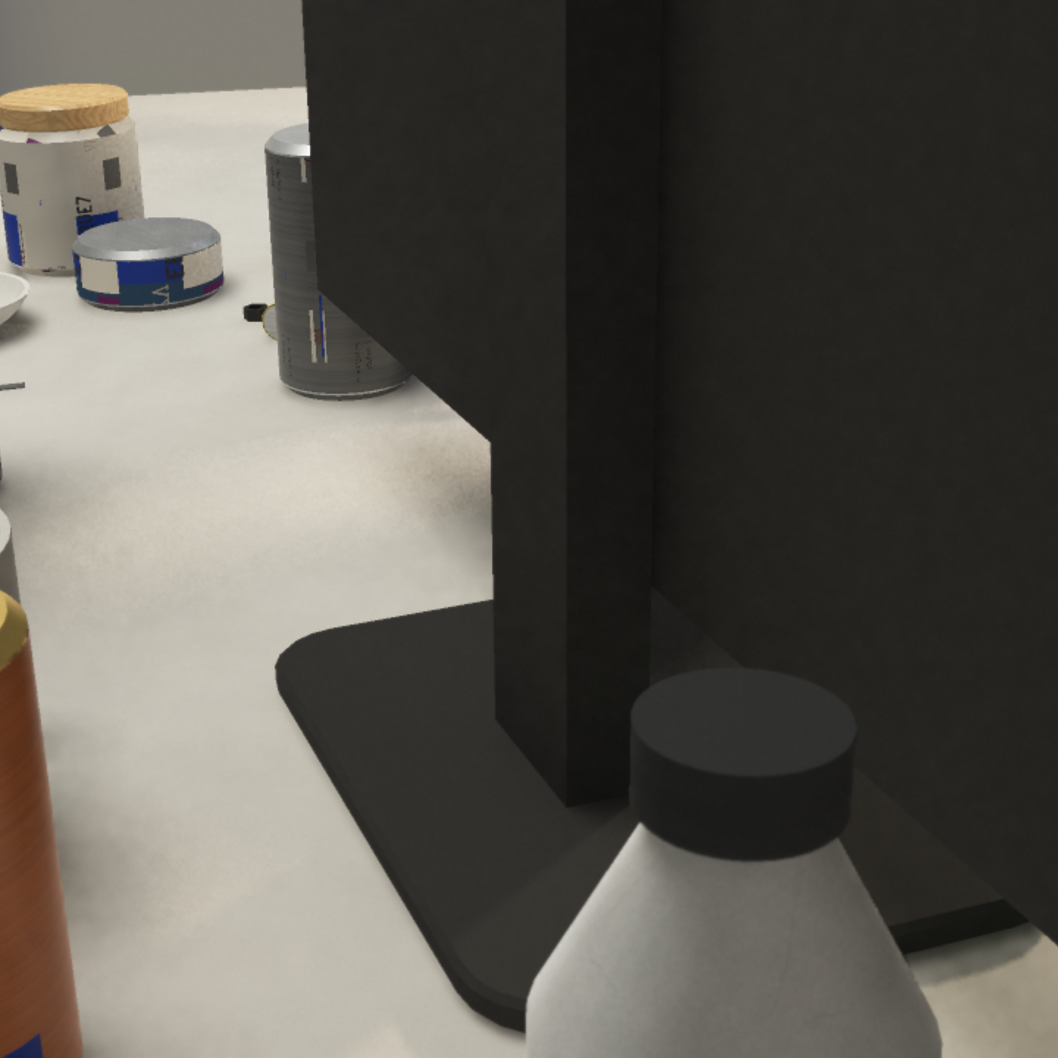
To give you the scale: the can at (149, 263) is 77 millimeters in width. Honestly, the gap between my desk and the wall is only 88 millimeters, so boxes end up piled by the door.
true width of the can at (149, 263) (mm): 77
